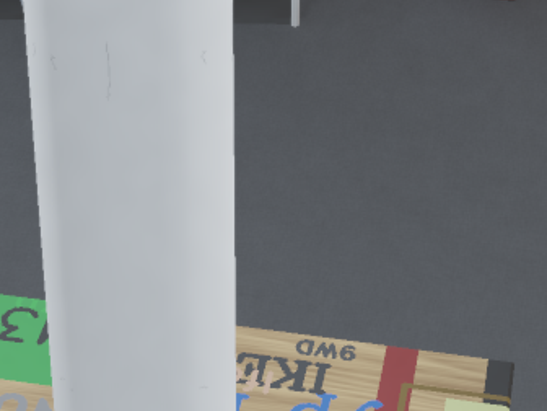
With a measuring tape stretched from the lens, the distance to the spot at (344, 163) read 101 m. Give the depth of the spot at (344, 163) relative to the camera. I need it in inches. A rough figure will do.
It looks closer to 101 inches, so I'd double-check that 101 m.
